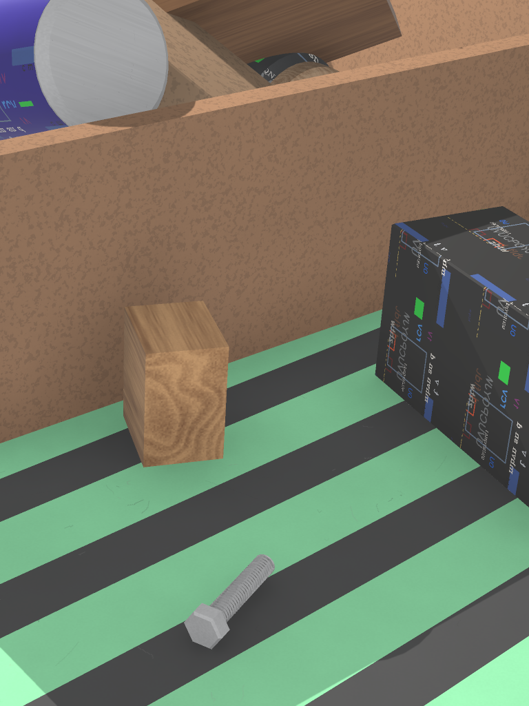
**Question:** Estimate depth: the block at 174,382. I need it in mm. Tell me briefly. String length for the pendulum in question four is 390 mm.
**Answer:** Close to 522 millimetres.

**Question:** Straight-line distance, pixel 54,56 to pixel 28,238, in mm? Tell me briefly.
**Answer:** 82 millimetres or so.

